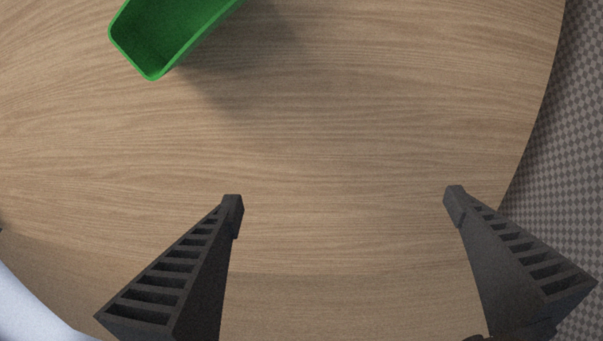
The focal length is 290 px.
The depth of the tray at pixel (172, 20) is 9.6 inches.
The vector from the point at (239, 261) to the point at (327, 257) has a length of 6 inches.
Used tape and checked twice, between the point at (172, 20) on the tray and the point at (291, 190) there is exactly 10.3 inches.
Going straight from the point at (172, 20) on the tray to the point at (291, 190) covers 10.3 inches.
